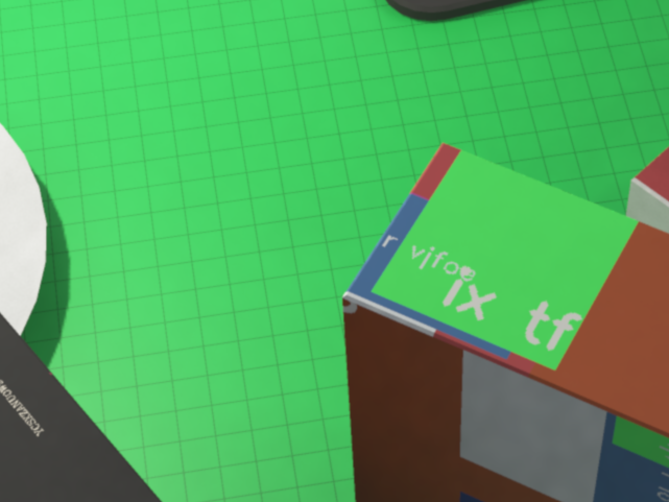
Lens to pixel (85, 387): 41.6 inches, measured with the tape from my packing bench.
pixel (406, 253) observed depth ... 24.6 inches
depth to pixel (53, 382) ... 28 inches
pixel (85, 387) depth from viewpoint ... 41.6 inches
